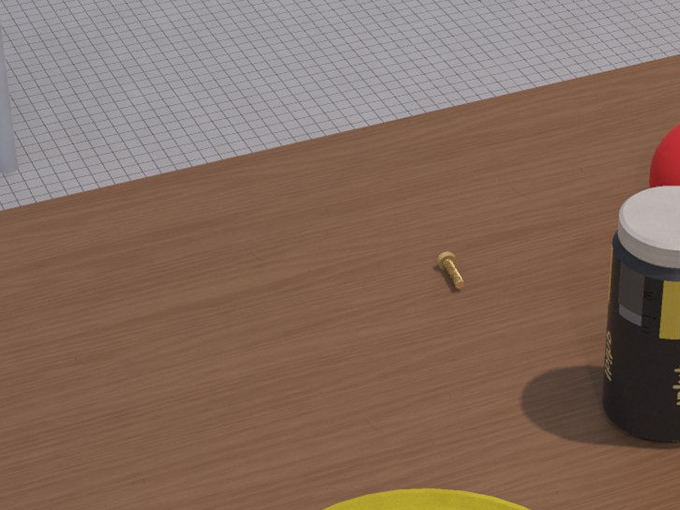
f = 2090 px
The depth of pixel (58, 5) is 123.4 inches.
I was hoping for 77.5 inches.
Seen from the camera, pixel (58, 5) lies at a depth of 123.4 inches.
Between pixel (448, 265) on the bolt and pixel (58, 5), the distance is 76.7 inches.
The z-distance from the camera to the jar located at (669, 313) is 43.3 inches.
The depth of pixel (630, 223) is 43.2 inches.
